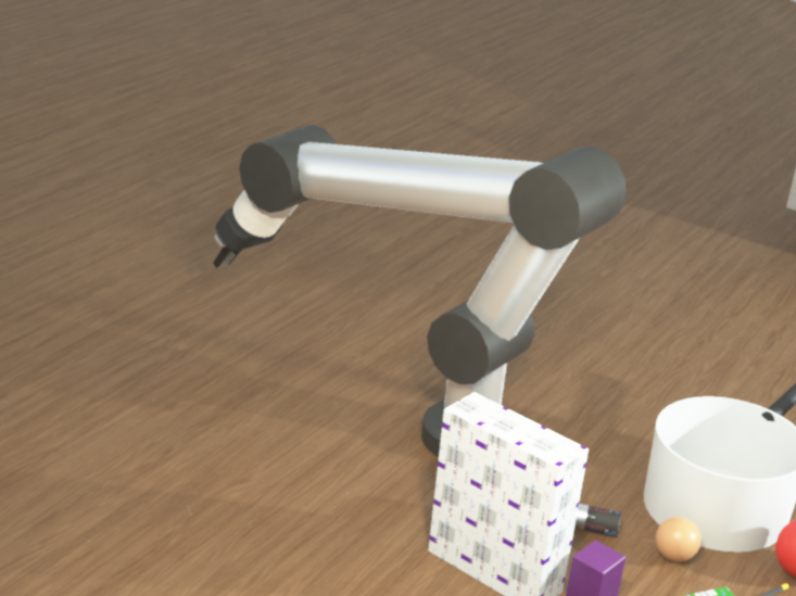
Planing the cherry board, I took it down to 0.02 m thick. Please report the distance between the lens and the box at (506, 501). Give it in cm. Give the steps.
Real size ≈ 17.8 cm
Opposite edges: (435, 490), (575, 515)
Apparent size = √((575 - 435)² + (515 - 490)²) = 142 px
Focal length ≈ 1360 px
Depth = focal length × real size / apparent size = 1360 × 17.8 / 142 = 170.5 cm
